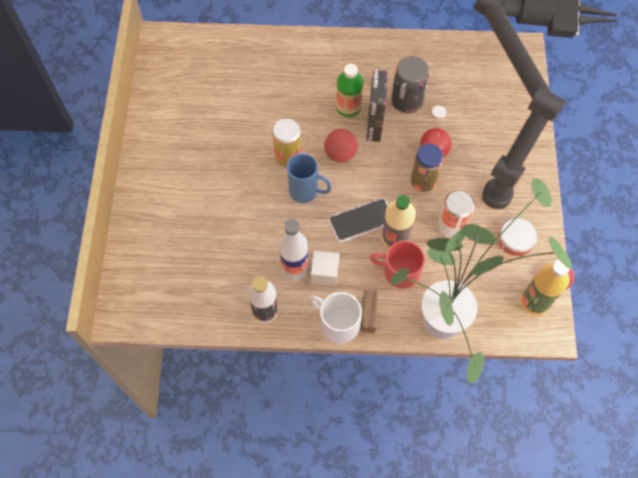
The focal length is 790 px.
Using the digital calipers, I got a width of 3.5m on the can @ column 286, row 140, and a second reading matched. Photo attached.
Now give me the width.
About 0.06m, going by the photo. Is 3.5m a typo?
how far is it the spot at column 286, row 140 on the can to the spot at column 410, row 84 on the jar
~0.33m
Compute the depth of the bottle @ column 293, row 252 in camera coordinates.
That's 1.65m.
